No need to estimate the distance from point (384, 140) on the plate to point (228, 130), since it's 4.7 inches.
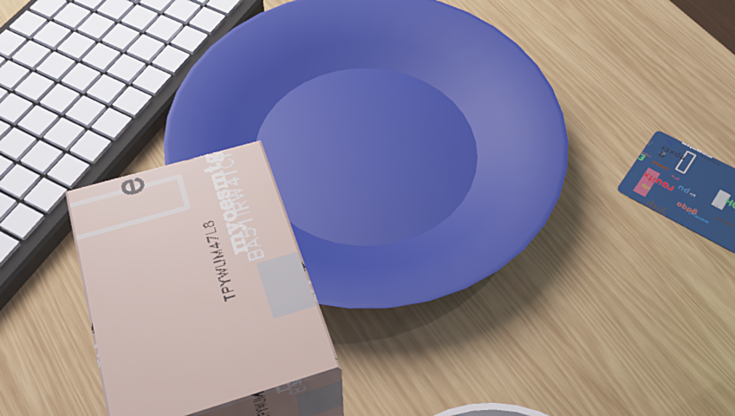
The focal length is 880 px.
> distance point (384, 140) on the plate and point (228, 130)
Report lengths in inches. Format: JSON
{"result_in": 4.7}
